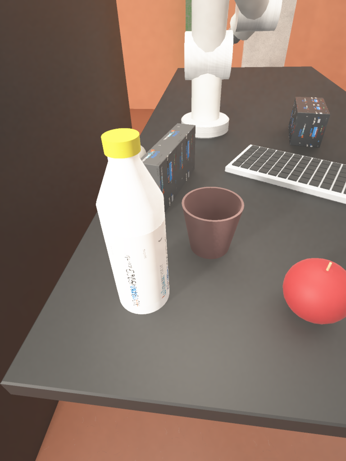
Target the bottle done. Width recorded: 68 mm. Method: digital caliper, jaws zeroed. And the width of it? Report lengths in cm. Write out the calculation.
Real size = 6.8 cm (given)
There's nothing to calculate: the width is 6.8 cm.
